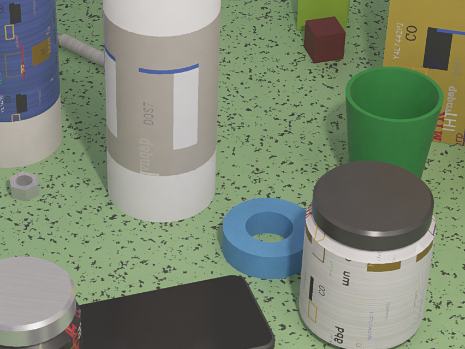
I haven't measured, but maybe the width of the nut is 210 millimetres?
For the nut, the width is 20 millimetres.
